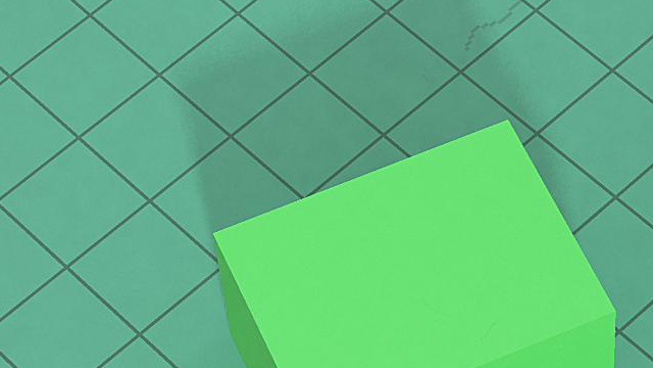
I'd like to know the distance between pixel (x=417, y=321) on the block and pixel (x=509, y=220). 2 cm.
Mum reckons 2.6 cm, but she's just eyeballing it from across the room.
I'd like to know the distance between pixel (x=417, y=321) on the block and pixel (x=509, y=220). 2 cm.
